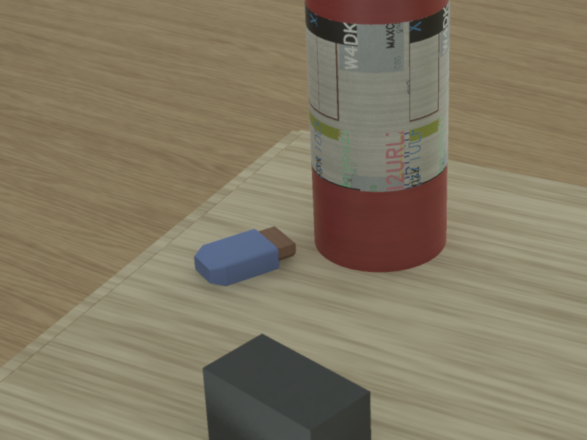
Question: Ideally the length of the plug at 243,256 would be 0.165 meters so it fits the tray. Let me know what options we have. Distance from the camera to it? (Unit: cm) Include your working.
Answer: Physical span ≈ 4.4 cm
Endpoints: (197, 271), (291, 240)
Span in pixels = sqrt((291 - 197)^2 + (271 - 240)^2) = 99 px
Focal length ≈ 1400 px
Distance = focal length * physical span / span in pixels = 1400 * 4.4 / 99 = 62.2 cm
